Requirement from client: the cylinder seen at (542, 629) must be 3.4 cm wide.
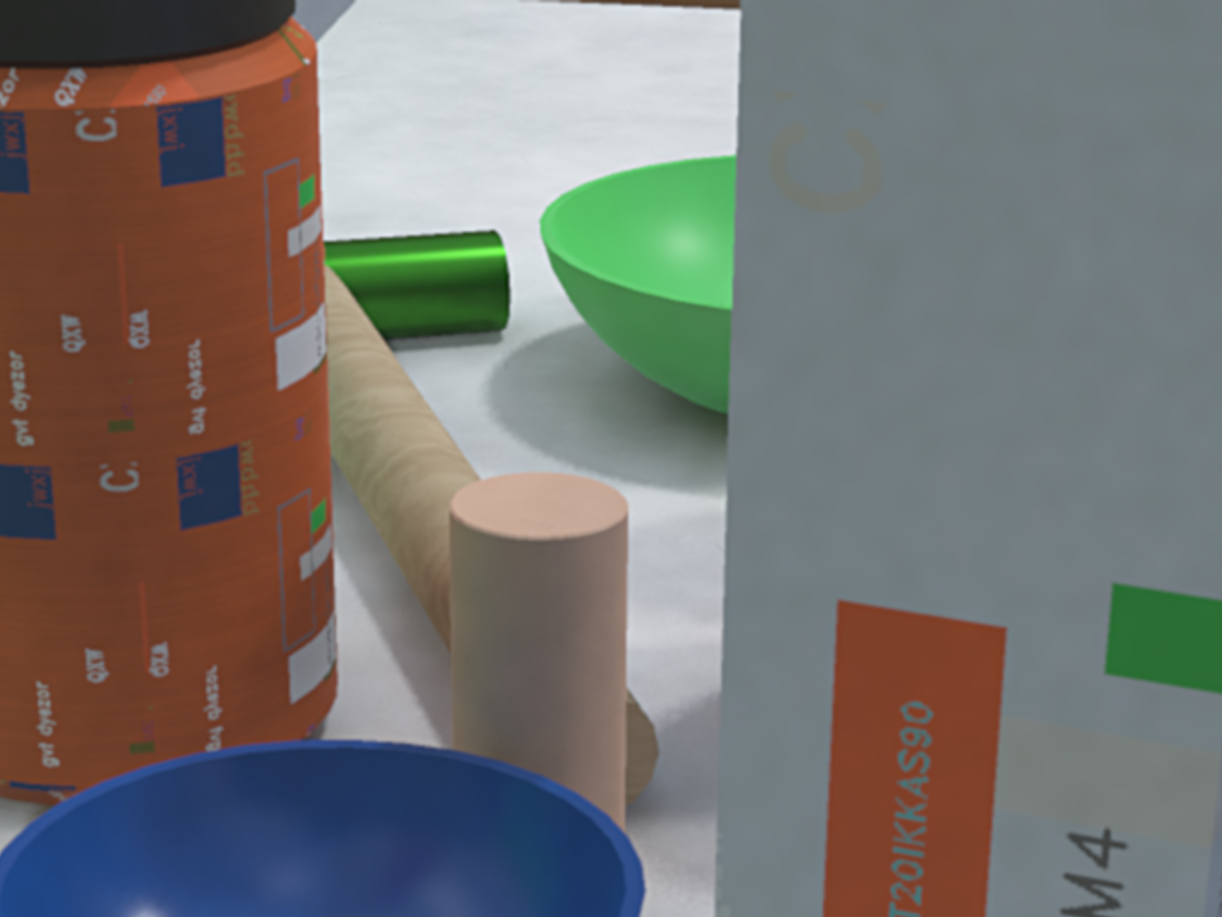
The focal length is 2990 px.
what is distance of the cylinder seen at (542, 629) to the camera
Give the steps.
True size ≈ 2.9 cm
Opposite edges: (452, 651), (625, 651)
Apparent size = 625 - 452 = 173 px
Distance = focal length × true size / apparent size = 2990 × 2.9 / 173 = 50.1 cm
